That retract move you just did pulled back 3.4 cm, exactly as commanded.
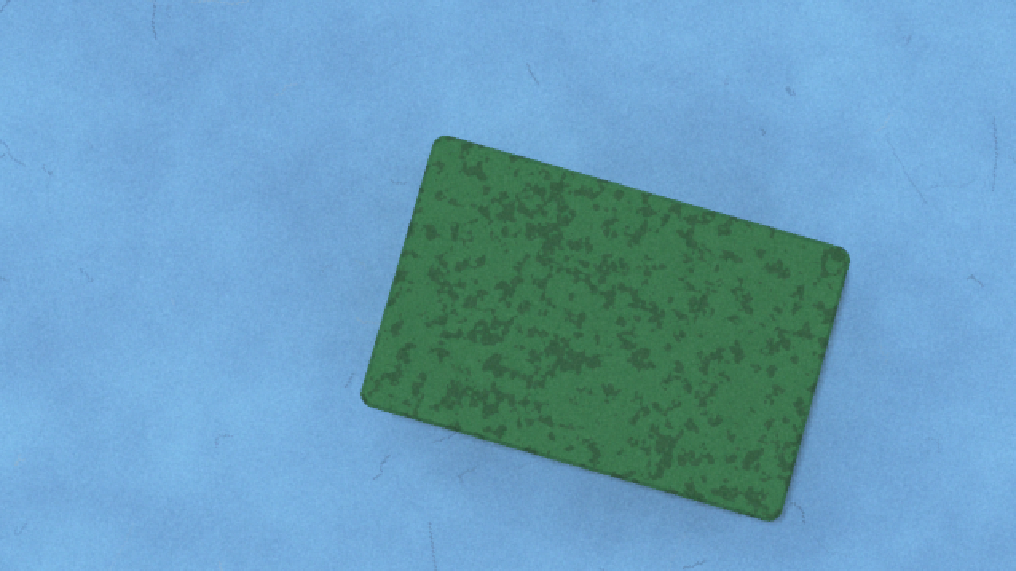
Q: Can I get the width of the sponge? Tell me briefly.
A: 6.7 cm wide.
